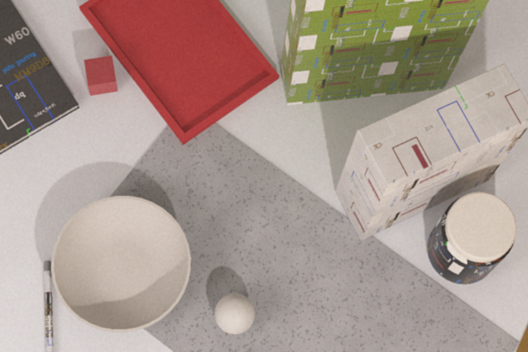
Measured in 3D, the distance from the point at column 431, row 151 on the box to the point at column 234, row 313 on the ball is 0.3 metres.
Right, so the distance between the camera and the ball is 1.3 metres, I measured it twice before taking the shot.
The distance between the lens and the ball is 1.3 metres.
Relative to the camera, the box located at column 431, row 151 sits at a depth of 1.2 metres.
